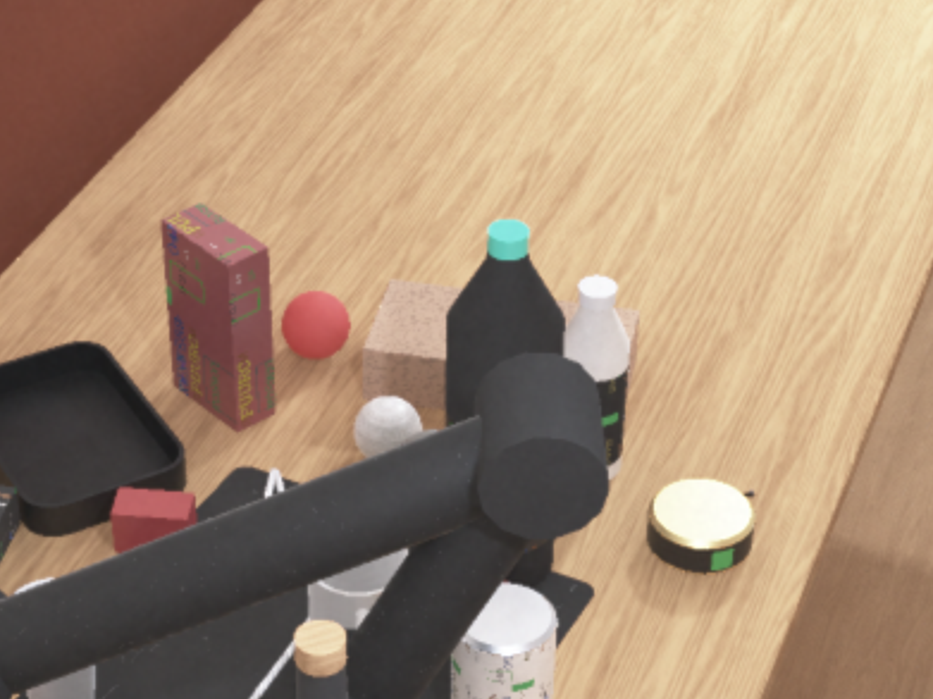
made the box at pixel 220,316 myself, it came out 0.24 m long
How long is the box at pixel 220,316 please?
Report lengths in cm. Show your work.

True size = 24.0 cm, as given
There's nothing to calculate: the length is 24.0 cm.
